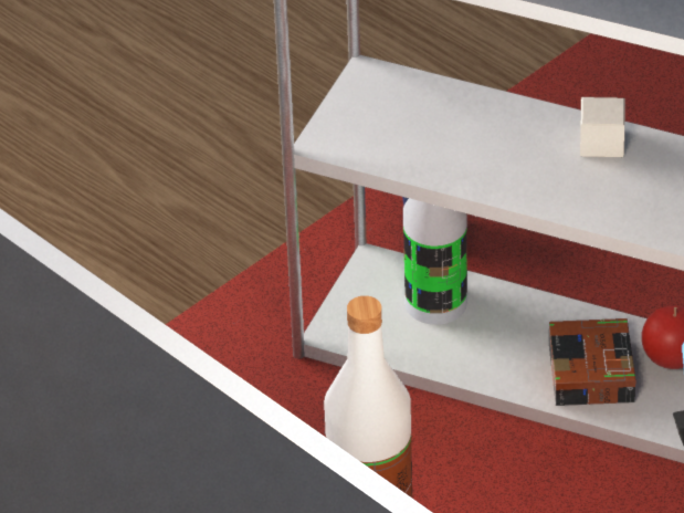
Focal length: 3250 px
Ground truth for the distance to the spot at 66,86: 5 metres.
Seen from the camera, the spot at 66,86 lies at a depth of 5 metres.
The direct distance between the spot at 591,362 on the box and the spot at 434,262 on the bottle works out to 0.18 metres.
